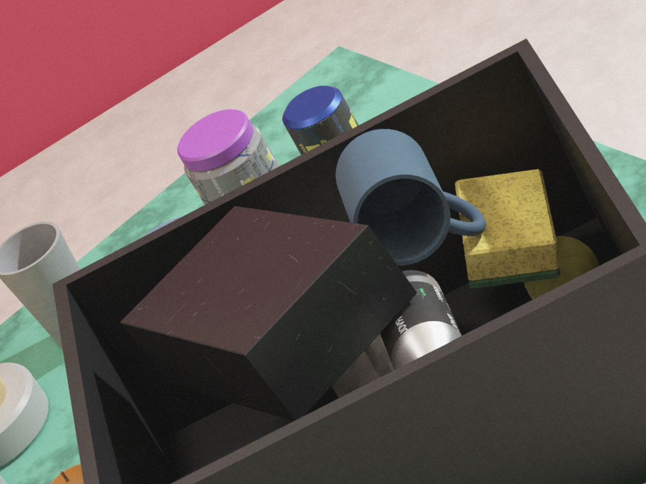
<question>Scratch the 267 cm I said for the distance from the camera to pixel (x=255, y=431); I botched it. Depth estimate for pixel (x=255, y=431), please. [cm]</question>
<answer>158</answer>
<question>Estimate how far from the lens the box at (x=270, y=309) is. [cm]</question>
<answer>135</answer>
